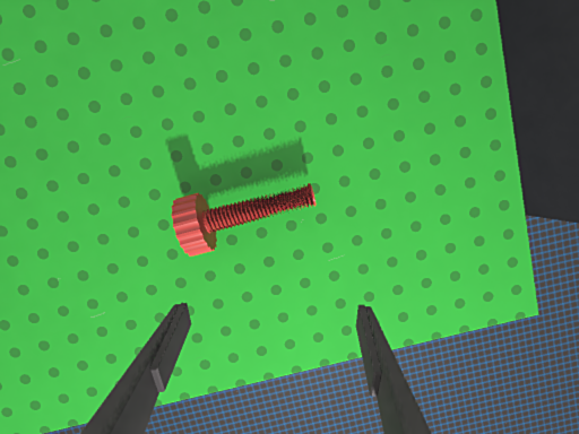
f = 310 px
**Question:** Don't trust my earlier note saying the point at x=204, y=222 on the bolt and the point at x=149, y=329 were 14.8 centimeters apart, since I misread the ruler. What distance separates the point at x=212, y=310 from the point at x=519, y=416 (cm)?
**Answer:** 160.9 centimeters

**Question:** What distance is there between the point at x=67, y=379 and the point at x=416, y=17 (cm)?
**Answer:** 44.7 centimeters

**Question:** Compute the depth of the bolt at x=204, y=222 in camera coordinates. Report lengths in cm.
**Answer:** 23.9 centimeters

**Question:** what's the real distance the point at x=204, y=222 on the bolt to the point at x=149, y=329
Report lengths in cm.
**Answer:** 12.6 centimeters

